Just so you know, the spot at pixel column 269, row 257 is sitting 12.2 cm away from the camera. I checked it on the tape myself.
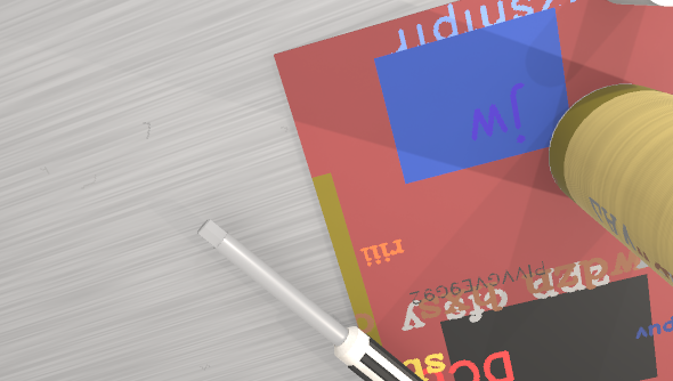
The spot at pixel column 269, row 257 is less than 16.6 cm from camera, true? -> Yes
